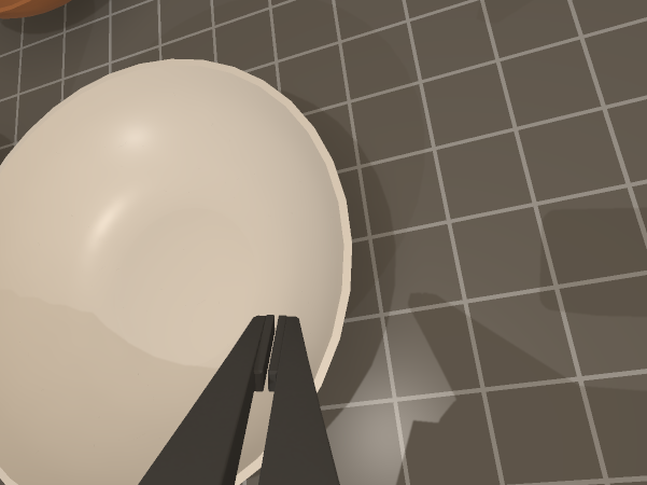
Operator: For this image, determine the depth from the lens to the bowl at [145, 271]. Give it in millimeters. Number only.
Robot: 247
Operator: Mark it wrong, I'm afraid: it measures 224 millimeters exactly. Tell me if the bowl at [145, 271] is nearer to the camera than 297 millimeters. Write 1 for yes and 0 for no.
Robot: 1
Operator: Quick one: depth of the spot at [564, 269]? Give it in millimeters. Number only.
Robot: 176
